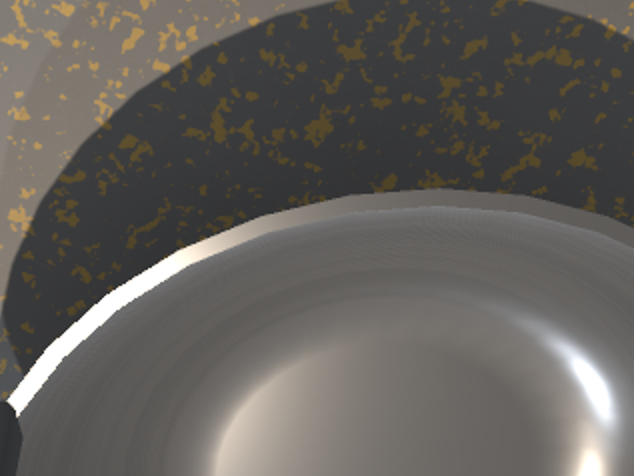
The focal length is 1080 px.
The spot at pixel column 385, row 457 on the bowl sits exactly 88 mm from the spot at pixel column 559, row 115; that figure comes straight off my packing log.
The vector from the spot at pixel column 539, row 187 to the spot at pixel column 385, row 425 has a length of 64 mm.
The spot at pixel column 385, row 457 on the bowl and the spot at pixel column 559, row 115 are 88 mm apart.
